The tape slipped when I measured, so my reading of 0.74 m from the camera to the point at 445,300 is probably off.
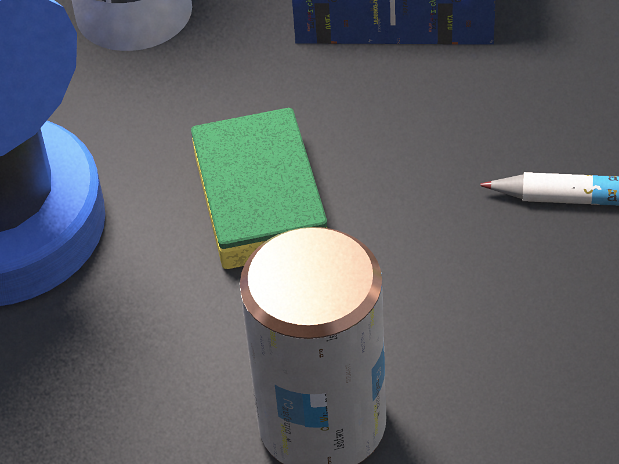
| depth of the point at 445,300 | 0.912 m |
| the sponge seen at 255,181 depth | 0.943 m |
